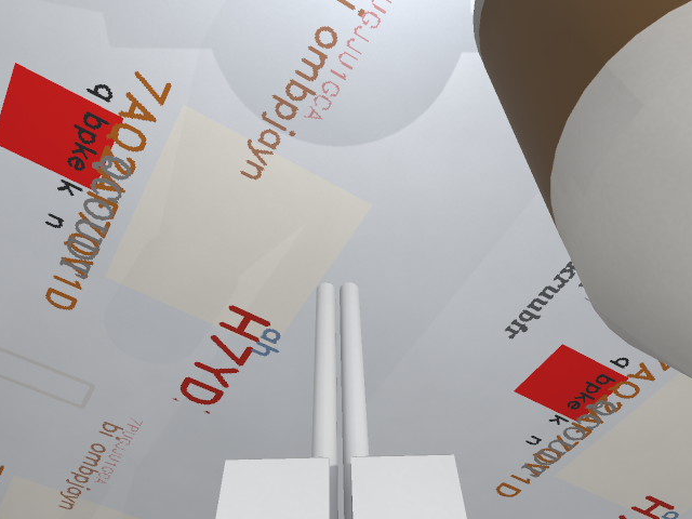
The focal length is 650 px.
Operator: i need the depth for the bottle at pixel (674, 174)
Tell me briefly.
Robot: Somewhere near 8.2 centimeters.
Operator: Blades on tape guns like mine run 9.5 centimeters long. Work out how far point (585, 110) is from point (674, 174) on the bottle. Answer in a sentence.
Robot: I'd say 2.4 centimeters.
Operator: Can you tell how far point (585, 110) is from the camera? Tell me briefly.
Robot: About 10.2 centimeters.
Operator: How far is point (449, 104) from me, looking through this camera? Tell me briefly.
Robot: Somewhere near 21.9 centimeters.
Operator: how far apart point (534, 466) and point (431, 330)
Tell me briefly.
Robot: Looks like 10.3 centimeters.
